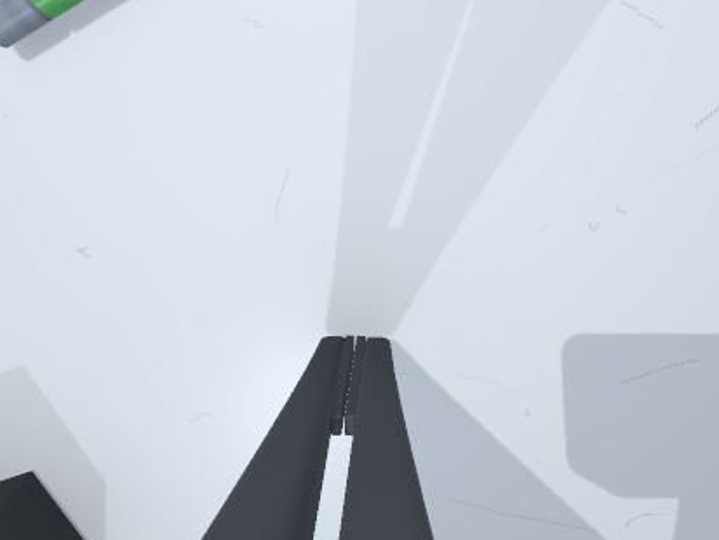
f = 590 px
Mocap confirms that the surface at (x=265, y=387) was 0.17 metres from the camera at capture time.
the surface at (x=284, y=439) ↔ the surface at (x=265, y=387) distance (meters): 0.06
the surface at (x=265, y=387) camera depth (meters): 0.17
